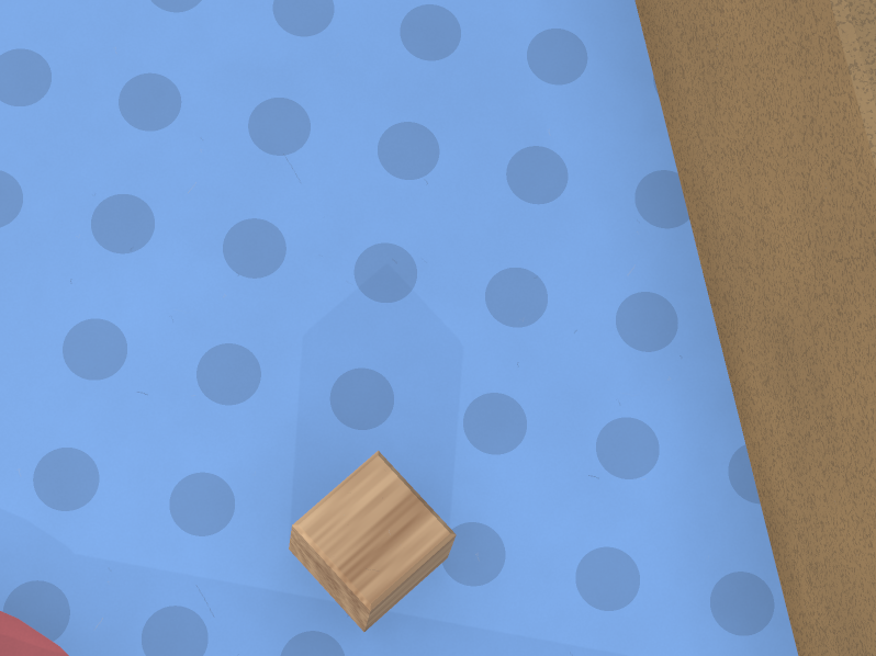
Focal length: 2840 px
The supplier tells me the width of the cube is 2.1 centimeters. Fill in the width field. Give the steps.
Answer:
Actual size: about 2.1 cm (from the question)
There's nothing to calculate: the width is 2.1 cm.
